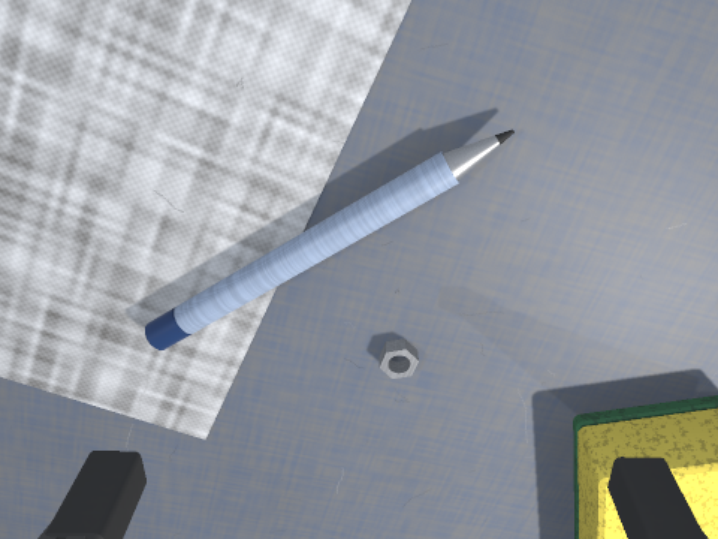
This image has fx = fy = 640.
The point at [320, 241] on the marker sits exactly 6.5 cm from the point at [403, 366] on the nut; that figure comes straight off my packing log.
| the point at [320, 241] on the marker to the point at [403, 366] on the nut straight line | 6.5 cm |
